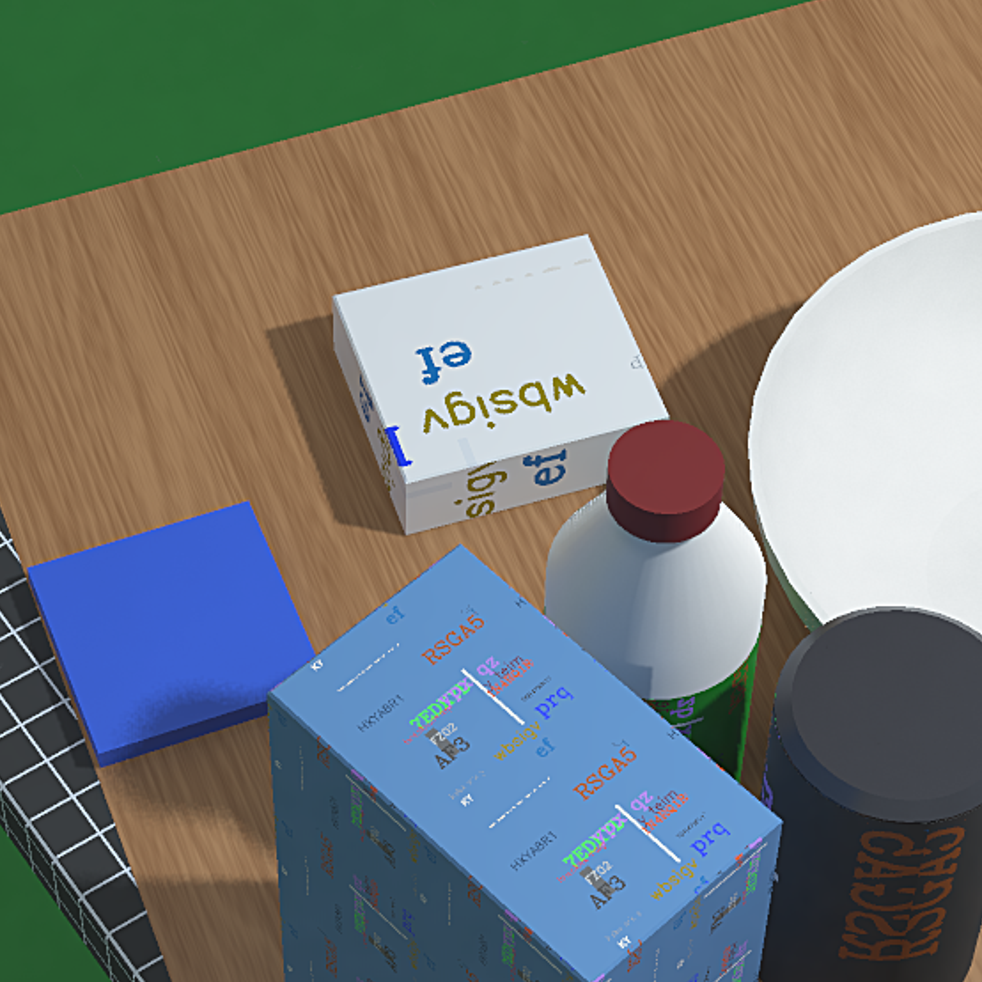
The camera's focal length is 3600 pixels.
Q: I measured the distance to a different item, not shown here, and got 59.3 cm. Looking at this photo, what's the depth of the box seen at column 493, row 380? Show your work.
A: True size ≈ 8.8 cm
Endpoints: (361, 417), (637, 346)
Size in pixels = sqrt((637 - 361)^2 + (417 - 346)^2) = 285 px
Depth = focal length * true size / size in pixels = 3600 * 8.8 / 285 = 111.2 cm
